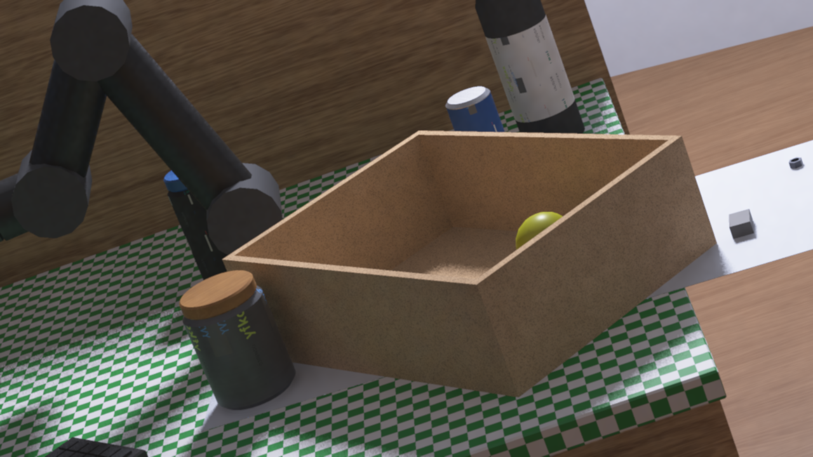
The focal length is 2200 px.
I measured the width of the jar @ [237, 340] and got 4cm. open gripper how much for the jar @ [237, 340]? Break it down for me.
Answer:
True size = 4.0 cm (given)
So the width is 4.0 cm.
